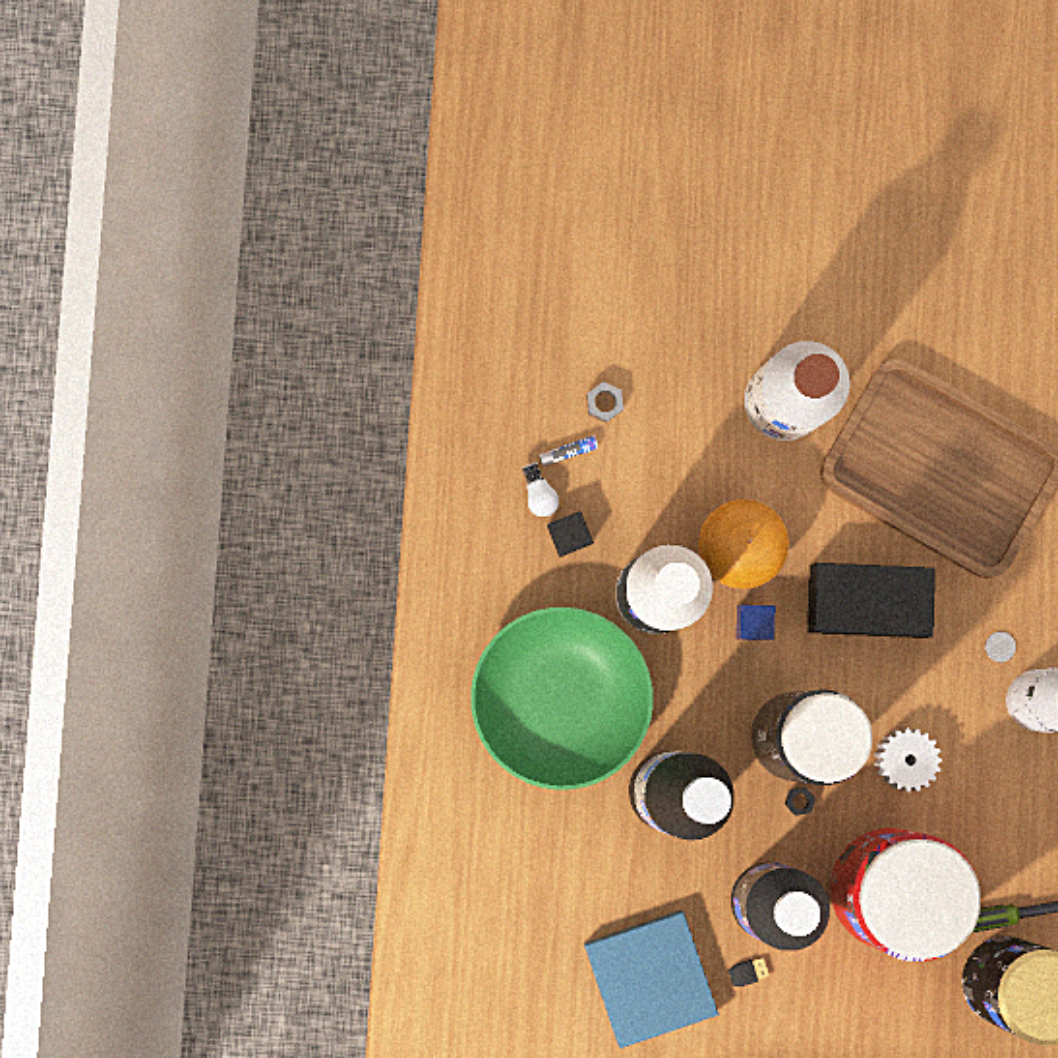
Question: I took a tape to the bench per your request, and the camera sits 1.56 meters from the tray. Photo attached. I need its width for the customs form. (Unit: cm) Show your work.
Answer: Distance from the camera = 156.0 cm, as given
Edges: (849, 415), (1033, 521)
Apparent size = √((1033 - 849)² + (521 - 415)²) = 212 px
Focal length ≈ 2650 px
Actual size = distance from the camera · apparent size / focal length = 156.0 · 212 / 2650 = 12.5 cm
